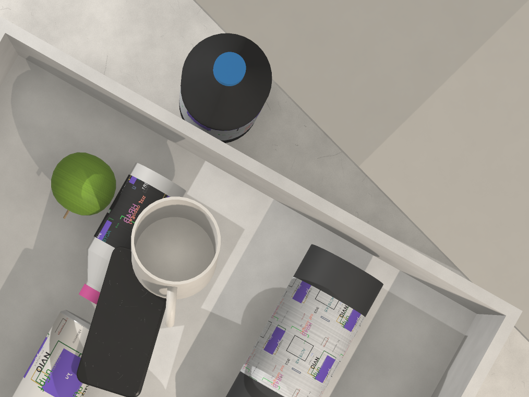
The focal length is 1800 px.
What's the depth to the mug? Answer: 6.1 feet
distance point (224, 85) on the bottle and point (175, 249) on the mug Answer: 0.8 feet
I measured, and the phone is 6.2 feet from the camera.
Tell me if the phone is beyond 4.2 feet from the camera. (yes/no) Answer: yes
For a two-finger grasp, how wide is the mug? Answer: 0.3 feet
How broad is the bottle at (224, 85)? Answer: 0.3 feet
